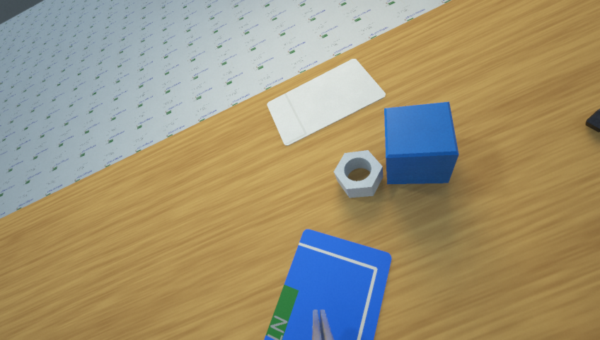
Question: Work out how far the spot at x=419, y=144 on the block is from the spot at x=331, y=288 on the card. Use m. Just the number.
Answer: 0.091

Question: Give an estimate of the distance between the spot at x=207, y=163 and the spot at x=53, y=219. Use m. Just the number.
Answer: 0.159

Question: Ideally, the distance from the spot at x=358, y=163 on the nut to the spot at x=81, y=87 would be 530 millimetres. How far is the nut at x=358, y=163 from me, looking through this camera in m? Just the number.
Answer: 0.177

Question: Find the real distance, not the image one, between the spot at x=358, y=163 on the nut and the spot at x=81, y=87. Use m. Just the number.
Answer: 2.443

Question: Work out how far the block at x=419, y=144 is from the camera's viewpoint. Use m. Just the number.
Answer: 0.14

